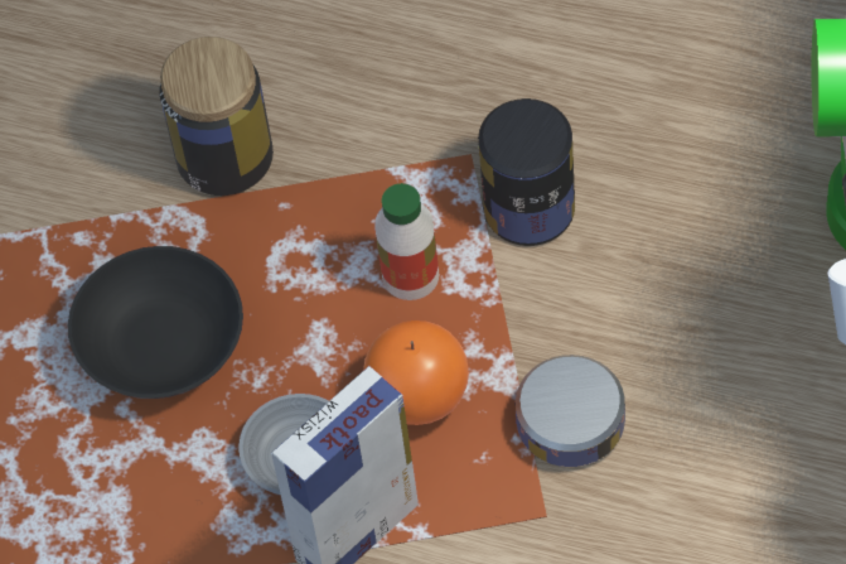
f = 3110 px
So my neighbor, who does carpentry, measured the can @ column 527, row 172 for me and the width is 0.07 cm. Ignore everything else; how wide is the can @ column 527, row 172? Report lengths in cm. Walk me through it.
0.07 cm can't be right, so I'll go by the picture.
Depth ≈ 244.1 cm
Endpoints: (481, 175), (573, 169)
Apparent size = √((573 - 481)² + (175 - 169)²) = 92 px
Real size = depth × apparent size / focal length = 244.1 × 92 / 3110 = 7.2 cm
